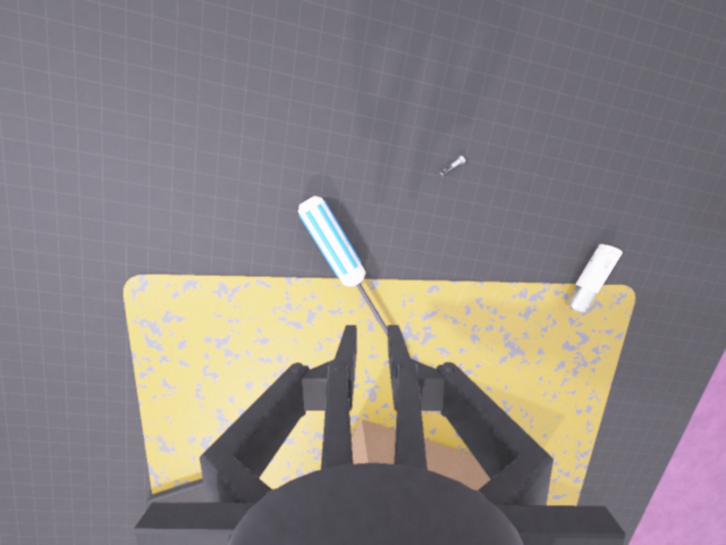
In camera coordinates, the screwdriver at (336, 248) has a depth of 0.196 m.
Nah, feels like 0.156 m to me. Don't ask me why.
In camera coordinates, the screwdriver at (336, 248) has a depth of 0.196 m.
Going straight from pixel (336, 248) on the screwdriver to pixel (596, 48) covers 0.209 m.
